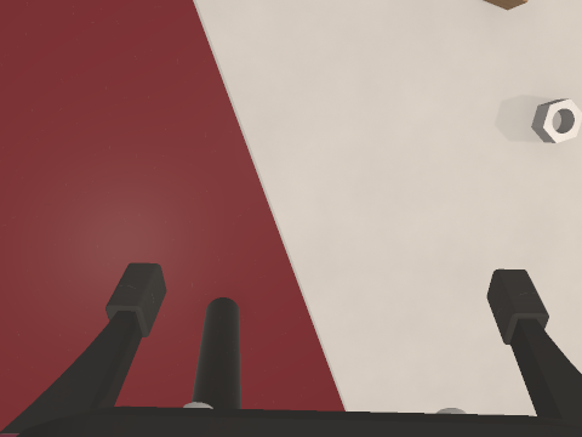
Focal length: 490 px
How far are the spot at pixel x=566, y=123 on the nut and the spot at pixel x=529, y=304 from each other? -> approx. 36 centimetres
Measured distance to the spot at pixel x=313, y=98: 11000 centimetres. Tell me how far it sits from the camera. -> 11000 centimetres can't be right. It looks like about 38 centimetres.
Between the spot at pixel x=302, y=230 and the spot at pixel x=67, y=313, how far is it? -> approx. 107.1 centimetres
